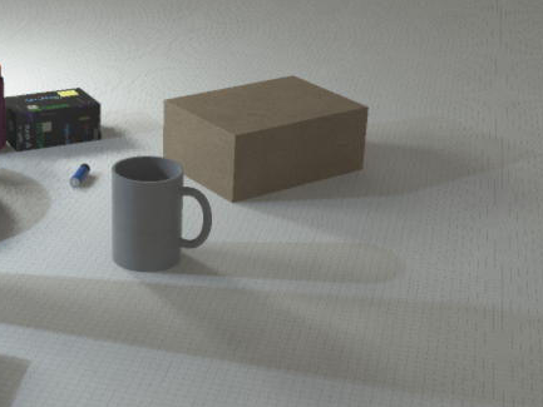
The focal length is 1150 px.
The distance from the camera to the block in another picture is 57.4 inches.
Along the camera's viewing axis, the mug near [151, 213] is 48.3 inches out.
